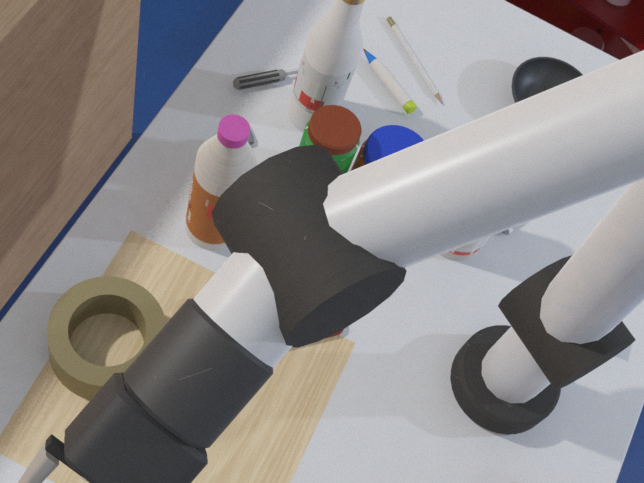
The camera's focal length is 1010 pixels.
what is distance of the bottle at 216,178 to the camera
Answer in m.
about 0.976 m
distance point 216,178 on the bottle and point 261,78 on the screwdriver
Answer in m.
about 0.264 m
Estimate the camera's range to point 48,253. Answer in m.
about 1.955 m
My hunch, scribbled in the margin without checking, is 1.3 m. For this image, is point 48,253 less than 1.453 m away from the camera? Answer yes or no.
no
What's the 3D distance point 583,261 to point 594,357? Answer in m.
about 0.127 m
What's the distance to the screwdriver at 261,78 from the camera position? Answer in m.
about 1.202 m
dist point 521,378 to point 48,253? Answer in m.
about 1.209 m
